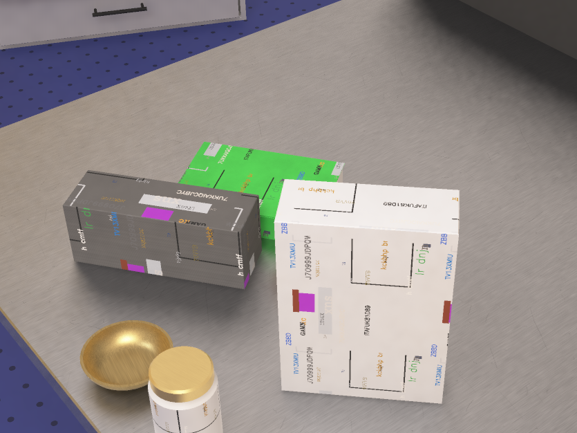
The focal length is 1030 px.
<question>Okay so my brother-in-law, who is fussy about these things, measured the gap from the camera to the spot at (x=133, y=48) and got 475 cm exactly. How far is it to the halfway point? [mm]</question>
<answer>2375</answer>
